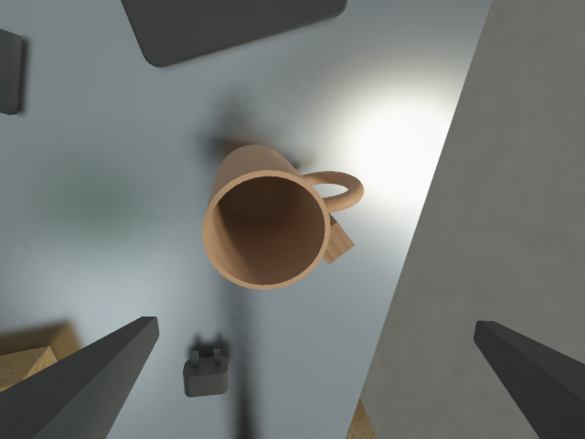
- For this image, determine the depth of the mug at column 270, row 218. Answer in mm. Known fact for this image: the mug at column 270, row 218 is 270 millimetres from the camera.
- 270 millimetres
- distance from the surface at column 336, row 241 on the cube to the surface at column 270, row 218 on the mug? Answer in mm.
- approximately 62 millimetres
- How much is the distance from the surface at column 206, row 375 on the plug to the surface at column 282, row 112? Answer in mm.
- approximately 254 millimetres
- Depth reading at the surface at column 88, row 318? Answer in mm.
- approximately 280 millimetres
